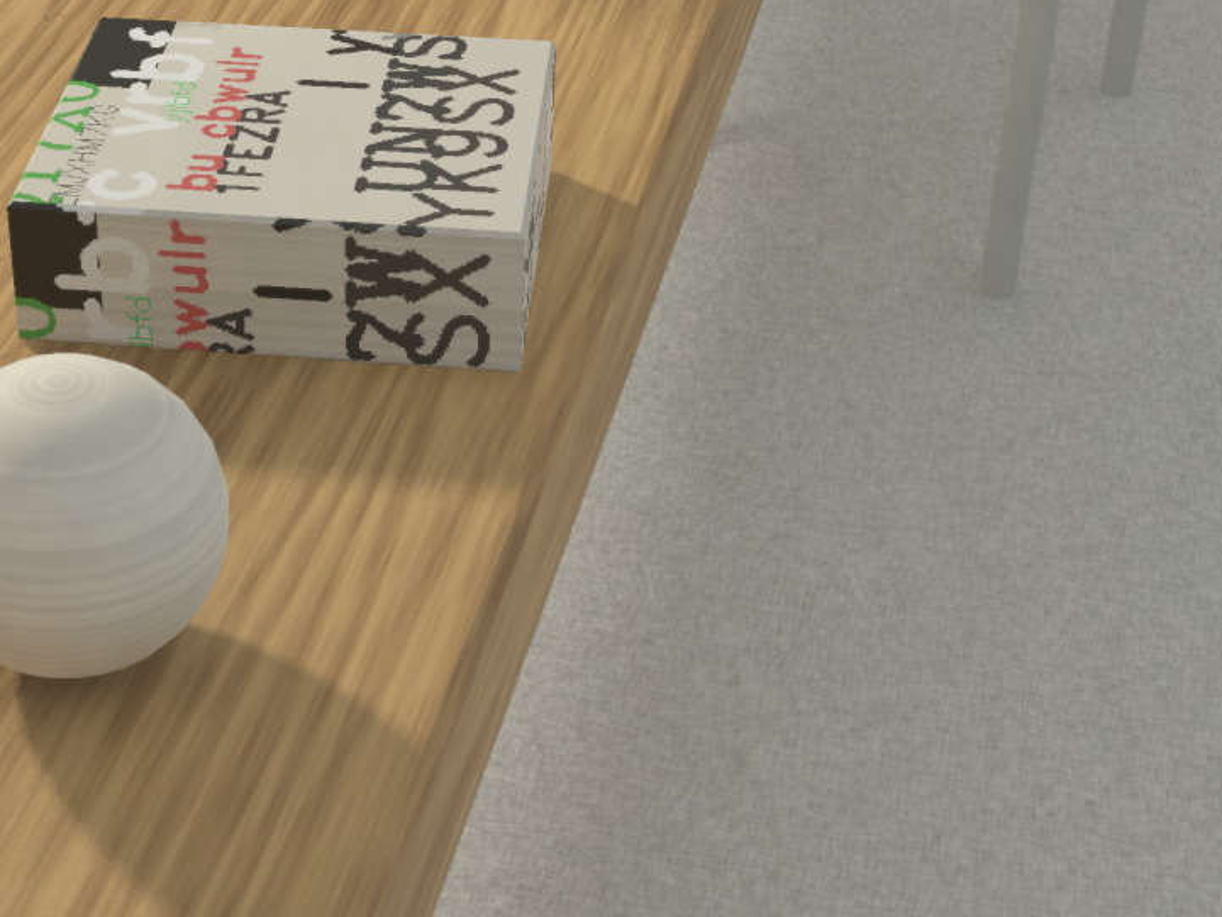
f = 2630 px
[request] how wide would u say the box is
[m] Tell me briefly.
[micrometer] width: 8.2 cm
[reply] 0.082 metres
